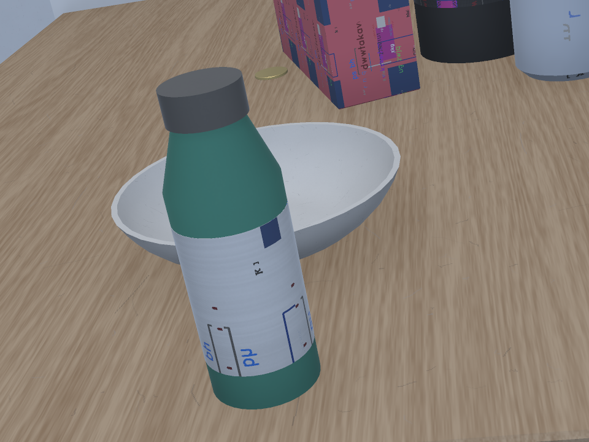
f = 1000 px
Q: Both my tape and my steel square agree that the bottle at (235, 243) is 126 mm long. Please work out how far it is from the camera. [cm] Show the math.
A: True size = 12.6 cm (as stated)
Endpoints: (198, 70), (268, 407)
Size in the image = √((268 - 198)² + (407 - 70)²) = 344 px
Distance = focal length · true size / size in the image = 1000 · 12.6 / 344 = 36.6 cm
